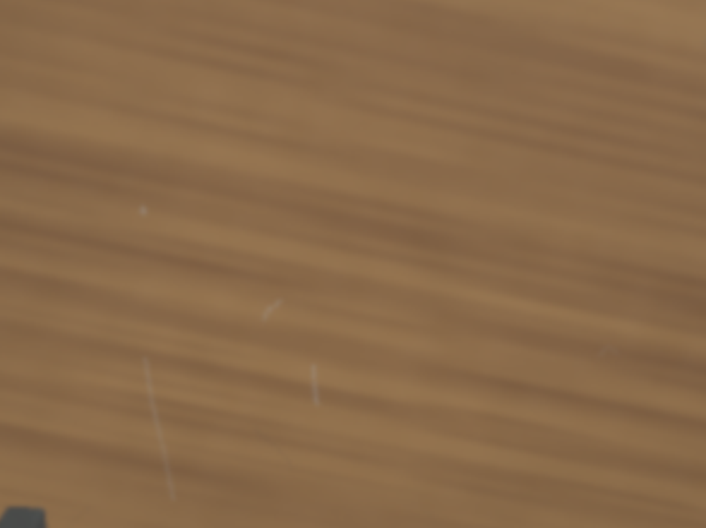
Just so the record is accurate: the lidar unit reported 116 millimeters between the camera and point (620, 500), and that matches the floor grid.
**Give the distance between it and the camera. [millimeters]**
116 millimeters.

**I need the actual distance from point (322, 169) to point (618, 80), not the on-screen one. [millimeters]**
32 millimeters.

